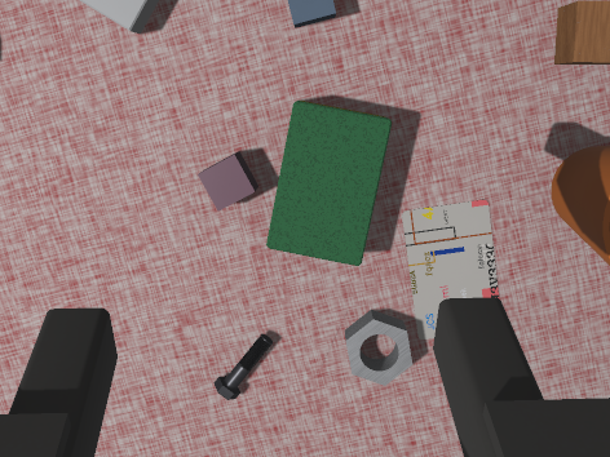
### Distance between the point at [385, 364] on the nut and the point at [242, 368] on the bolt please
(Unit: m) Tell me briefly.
approx 0.092 meters

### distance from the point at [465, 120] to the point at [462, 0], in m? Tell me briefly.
Looks like 0.072 meters.

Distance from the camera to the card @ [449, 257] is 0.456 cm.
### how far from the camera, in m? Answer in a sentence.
0.456 cm can't be right. It looks like about 0.456 meters.

